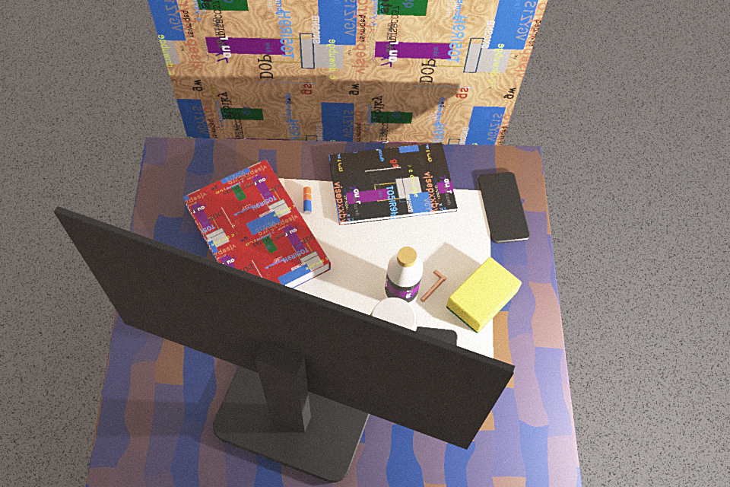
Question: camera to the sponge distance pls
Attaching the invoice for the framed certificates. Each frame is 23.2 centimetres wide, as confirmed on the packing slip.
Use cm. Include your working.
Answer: Physical size ≈ 7.4 cm
Edge pixels: (466, 278), (499, 310)
Apparent size = √((499 − 466)² + (310 − 278)²) = 46 px
Focal length ≈ 770 px
Distance from the camera = focal length × physical size / apparent size = 770 × 7.4 / 46 = 123.9 cm
